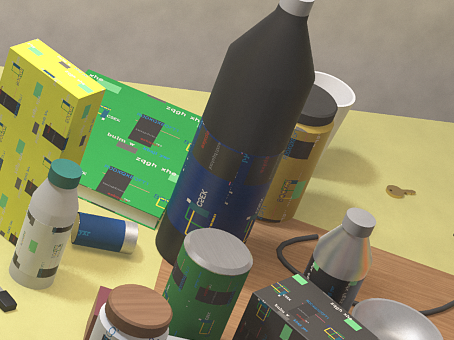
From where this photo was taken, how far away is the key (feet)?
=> 6.3 ft
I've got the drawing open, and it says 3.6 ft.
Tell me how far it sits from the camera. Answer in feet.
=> 3.6 ft
